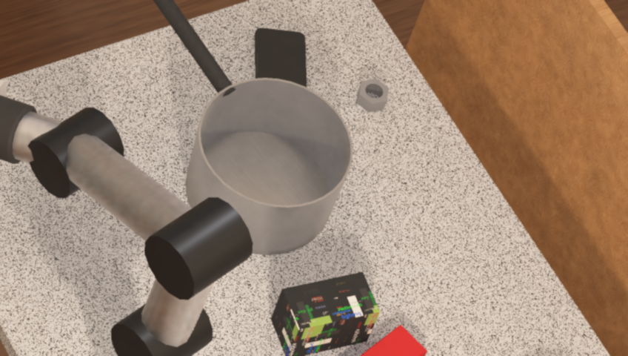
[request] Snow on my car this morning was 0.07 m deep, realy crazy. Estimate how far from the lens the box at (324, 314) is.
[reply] 3.05 m.
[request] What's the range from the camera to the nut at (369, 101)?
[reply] 3.32 m.
